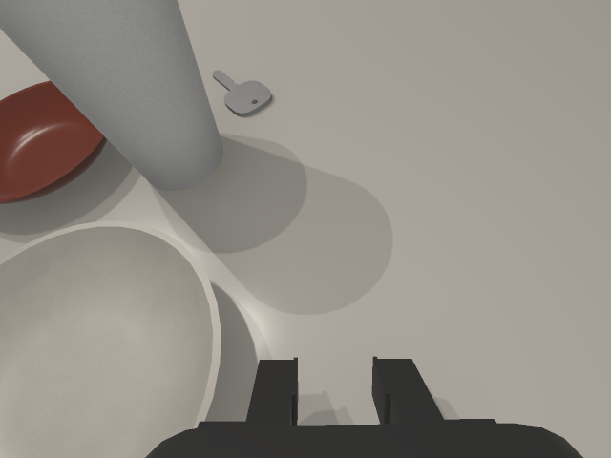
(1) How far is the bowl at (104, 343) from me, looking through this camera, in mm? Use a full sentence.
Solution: The depth of the bowl at (104, 343) is 164 mm.
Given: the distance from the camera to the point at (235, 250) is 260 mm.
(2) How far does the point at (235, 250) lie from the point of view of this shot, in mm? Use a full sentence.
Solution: The camera sees the point at (235, 250) at a depth of 260 mm.
